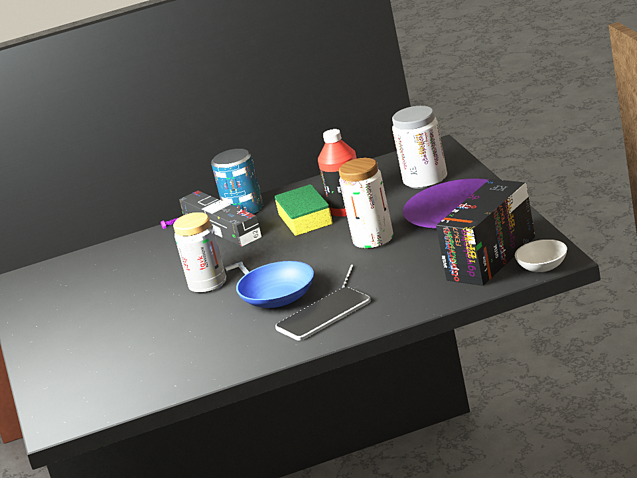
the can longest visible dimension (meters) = 0.11
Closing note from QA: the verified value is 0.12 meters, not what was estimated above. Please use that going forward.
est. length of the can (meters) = 0.12
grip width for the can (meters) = 0.08
